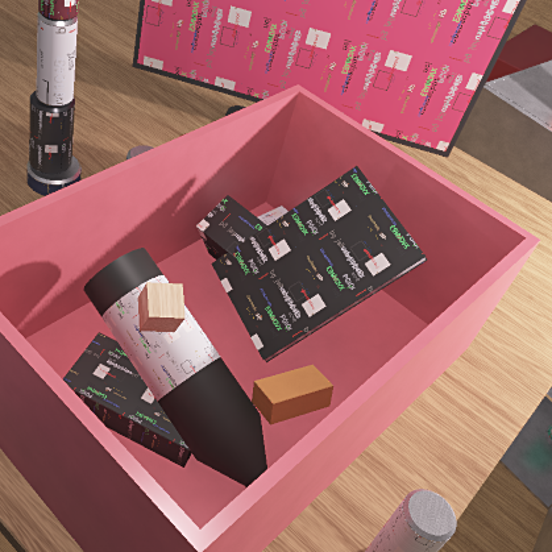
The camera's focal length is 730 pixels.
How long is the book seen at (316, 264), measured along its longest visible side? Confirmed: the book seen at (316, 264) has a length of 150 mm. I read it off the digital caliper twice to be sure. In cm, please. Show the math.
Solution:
Real size = 15.0 cm (given)
So the length is 15.0 cm.
